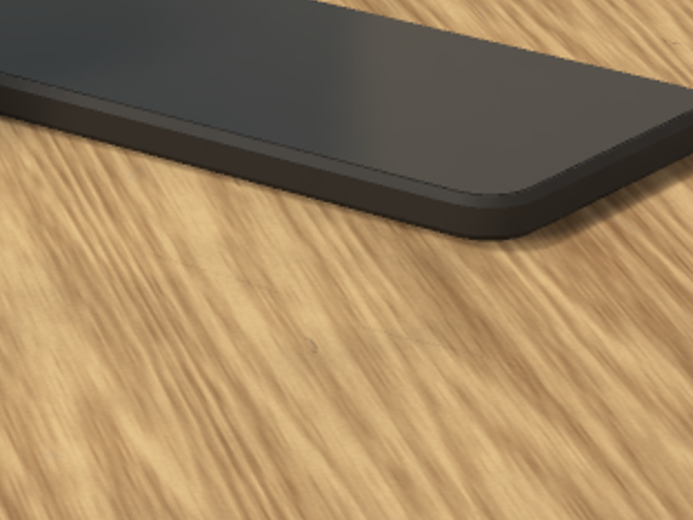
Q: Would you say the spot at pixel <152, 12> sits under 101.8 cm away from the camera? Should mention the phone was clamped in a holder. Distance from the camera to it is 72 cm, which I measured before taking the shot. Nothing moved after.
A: Yes
